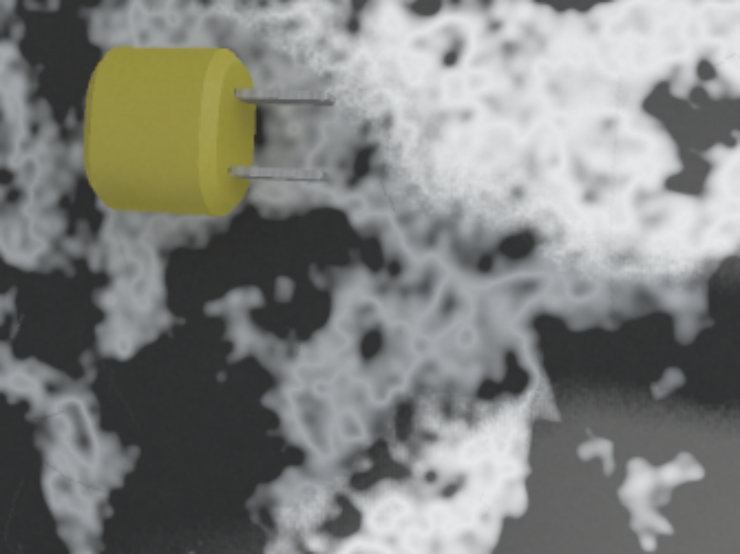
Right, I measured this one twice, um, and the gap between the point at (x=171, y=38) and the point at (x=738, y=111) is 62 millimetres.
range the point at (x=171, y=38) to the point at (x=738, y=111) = 62 millimetres
